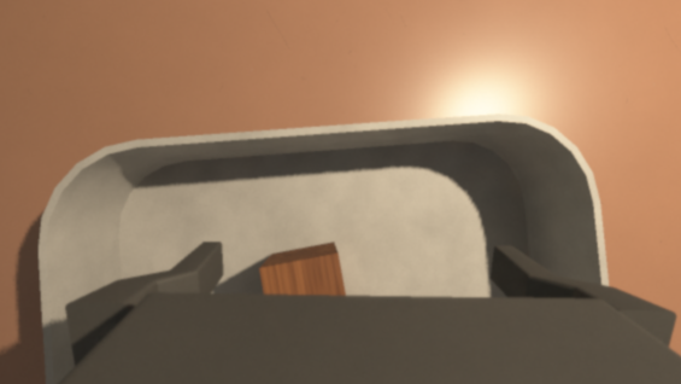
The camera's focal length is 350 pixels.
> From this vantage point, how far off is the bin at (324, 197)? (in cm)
Looks like 23.7 centimeters.
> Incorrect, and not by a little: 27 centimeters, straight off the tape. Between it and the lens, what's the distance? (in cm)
It's 27 centimeters away.
